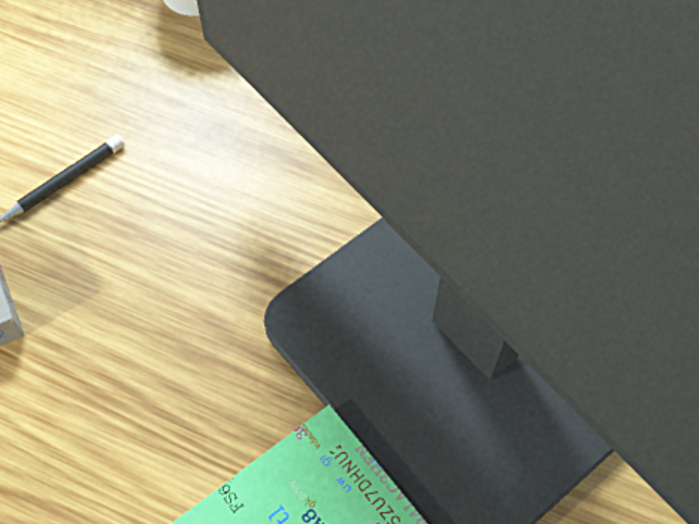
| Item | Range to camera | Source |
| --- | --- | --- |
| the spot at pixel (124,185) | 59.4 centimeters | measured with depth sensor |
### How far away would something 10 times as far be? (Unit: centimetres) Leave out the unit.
594

